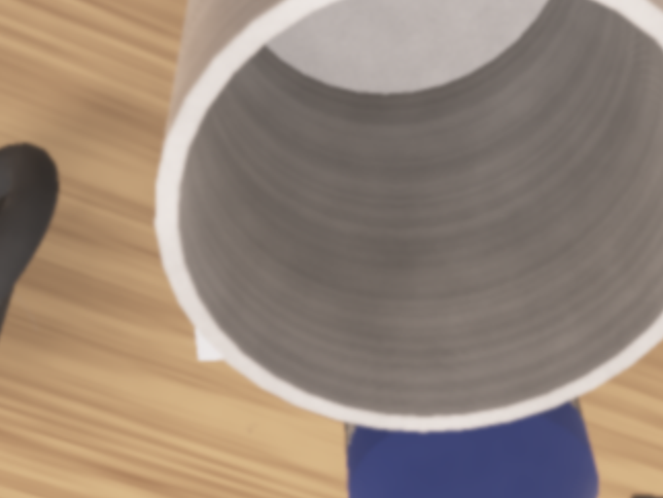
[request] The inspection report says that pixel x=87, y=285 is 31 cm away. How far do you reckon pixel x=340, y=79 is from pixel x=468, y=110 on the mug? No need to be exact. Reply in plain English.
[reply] Going straight from pixel x=468, y=110 on the mug to pixel x=340, y=79 covers 3 cm.
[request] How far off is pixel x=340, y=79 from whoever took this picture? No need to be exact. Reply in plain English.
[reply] The distance between the lens and pixel x=340, y=79 is 27 cm.
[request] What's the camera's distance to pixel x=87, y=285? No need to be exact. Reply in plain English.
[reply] The range from the camera to pixel x=87, y=285 is 31 cm.
